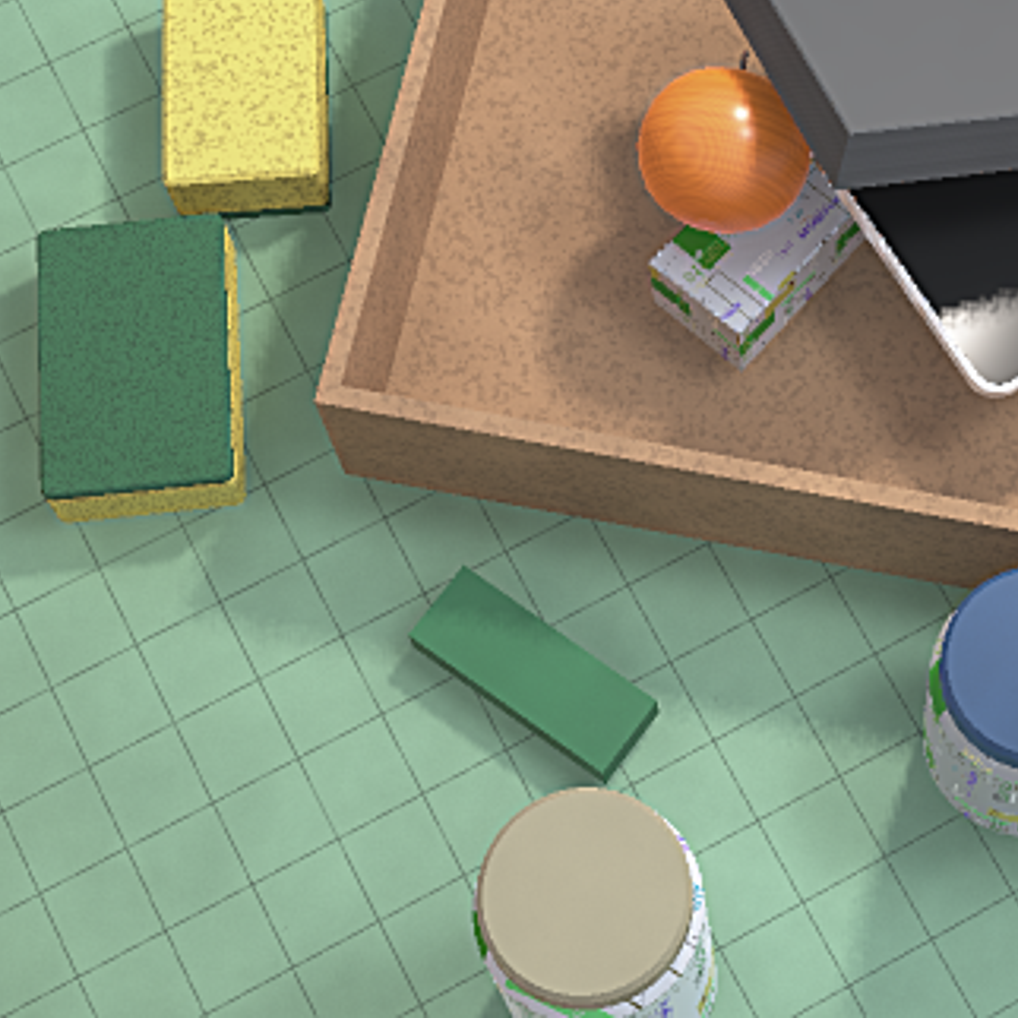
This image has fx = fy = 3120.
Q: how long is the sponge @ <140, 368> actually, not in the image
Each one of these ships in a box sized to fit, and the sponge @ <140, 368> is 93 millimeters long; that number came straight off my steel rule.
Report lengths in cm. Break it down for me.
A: Real size ≈ 9.3 cm (from the question)
There's nothing to calculate: the length is 9.3 cm.
